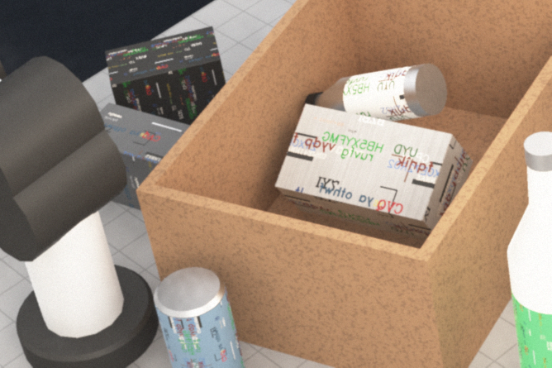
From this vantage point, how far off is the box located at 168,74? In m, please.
Close to 2.07 m.
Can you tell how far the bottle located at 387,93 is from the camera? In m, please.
Roughly 1.9 m from the viewpoint.
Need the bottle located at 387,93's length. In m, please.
It's about 0.13 m long.
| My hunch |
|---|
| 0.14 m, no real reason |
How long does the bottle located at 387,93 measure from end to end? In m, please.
0.13 m, roughly.
